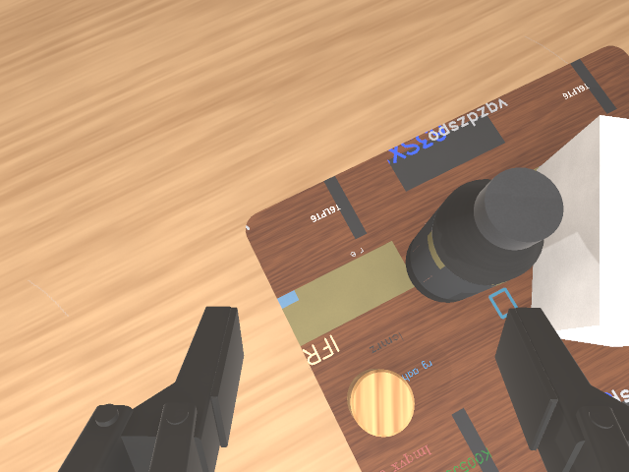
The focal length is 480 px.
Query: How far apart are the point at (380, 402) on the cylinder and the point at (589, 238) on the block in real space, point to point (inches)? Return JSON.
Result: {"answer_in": 5.2}
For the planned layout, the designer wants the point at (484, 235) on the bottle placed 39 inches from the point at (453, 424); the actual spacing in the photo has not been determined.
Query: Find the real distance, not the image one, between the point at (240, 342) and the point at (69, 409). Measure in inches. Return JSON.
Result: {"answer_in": 7.5}
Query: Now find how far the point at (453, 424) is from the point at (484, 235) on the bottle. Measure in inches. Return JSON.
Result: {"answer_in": 5.2}
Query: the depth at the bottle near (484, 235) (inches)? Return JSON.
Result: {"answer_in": 7.6}
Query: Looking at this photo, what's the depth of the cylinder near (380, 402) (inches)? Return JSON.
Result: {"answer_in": 9.7}
